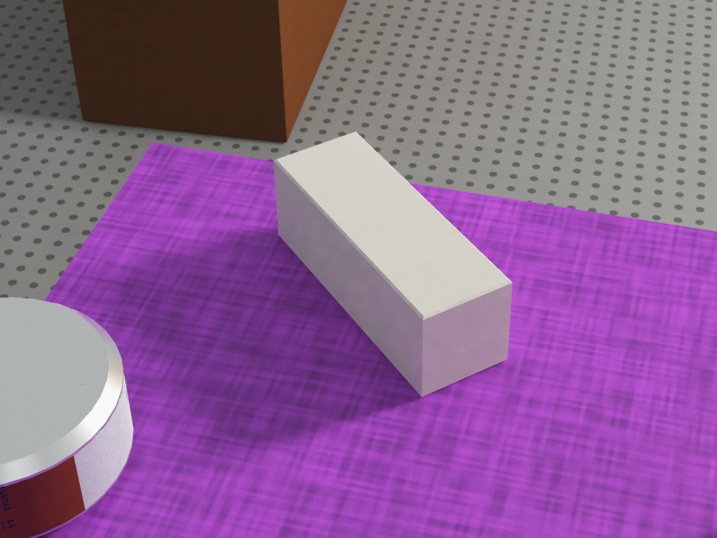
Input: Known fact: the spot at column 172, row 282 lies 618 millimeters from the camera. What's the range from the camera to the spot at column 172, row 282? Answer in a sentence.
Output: No need to estimate: it's 618 millimeters.
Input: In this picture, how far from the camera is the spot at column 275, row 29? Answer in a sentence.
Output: It's 1887 millimeters away.
